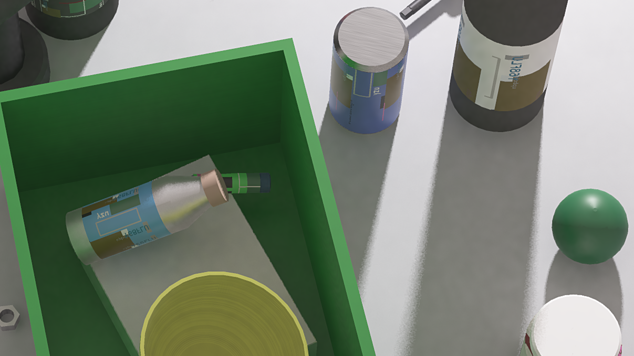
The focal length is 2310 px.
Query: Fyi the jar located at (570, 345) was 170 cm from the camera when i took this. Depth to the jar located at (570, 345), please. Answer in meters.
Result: 1.7
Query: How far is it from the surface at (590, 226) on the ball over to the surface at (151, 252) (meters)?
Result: 0.34
